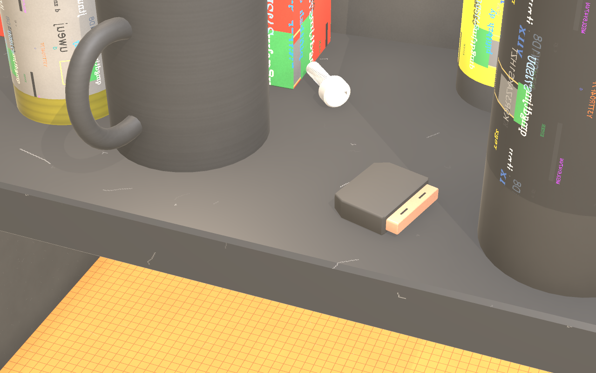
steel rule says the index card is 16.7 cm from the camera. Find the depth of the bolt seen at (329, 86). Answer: ~53 cm
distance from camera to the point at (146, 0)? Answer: ~44.1 cm
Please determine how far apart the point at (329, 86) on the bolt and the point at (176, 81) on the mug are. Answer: ~9.8 cm
